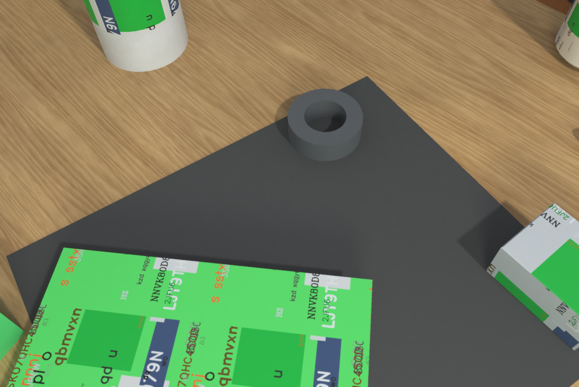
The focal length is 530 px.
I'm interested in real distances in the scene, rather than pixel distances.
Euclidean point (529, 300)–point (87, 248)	290 mm.
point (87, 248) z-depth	364 mm.
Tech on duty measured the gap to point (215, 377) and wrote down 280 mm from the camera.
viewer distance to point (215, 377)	280 mm.
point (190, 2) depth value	507 mm.
